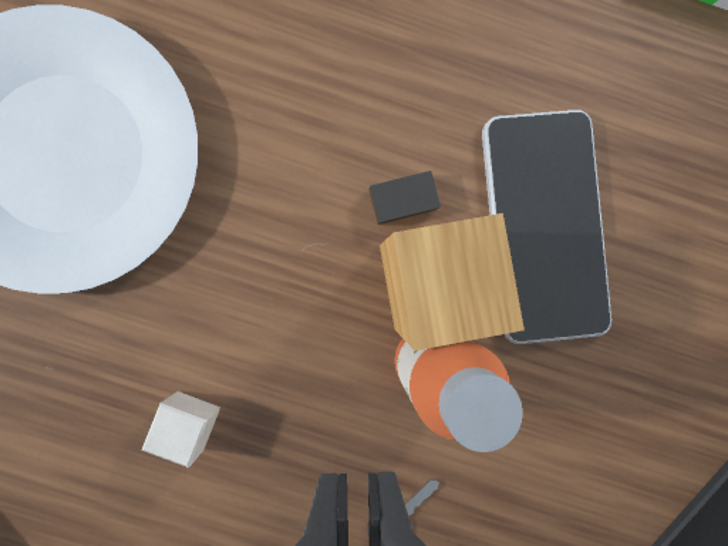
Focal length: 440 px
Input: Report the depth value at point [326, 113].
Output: ~11 in
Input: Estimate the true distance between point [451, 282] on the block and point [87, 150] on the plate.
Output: ~9.2 in
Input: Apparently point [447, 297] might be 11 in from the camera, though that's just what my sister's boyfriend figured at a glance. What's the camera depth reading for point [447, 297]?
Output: ~7.8 in
